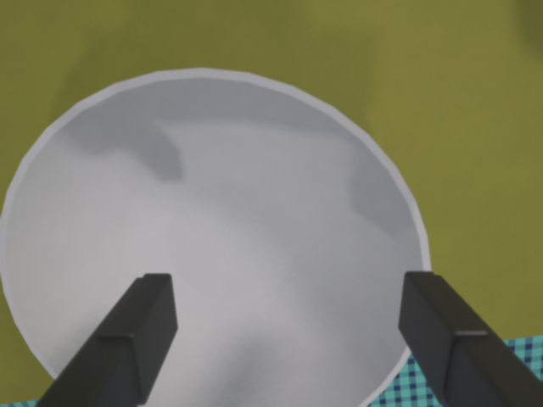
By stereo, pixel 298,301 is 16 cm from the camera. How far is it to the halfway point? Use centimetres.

8 cm

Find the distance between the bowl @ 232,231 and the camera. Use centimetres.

15.4 cm

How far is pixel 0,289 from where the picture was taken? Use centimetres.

17.1 cm

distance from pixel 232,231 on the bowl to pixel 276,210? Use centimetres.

2.4 cm

